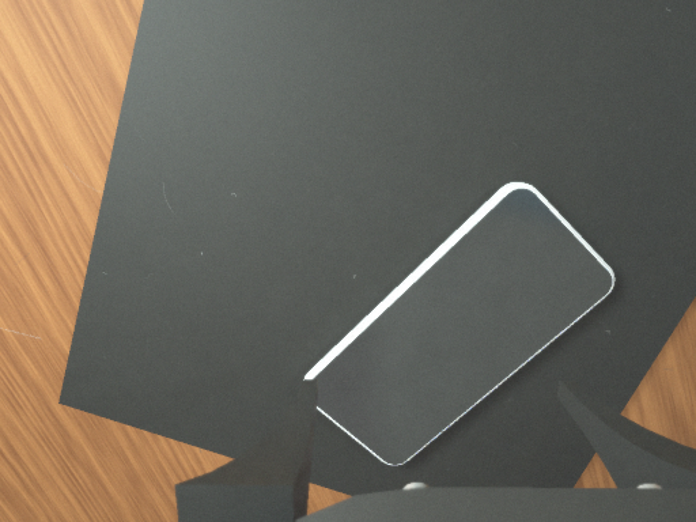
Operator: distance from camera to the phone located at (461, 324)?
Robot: 0.22 metres
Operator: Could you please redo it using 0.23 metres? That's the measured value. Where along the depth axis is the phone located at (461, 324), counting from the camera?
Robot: 0.23 metres
